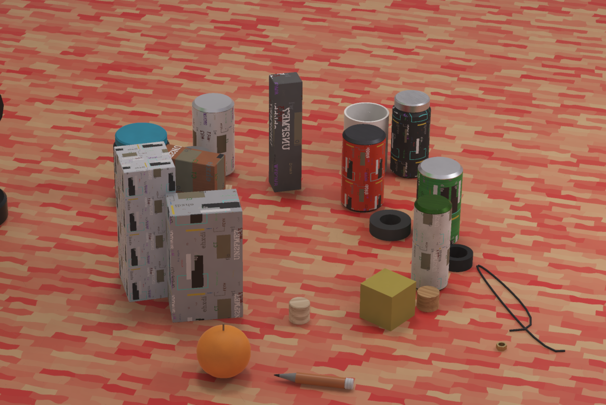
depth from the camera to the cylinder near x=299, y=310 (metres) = 2.52
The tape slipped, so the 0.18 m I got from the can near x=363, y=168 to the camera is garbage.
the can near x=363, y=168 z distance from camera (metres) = 2.77
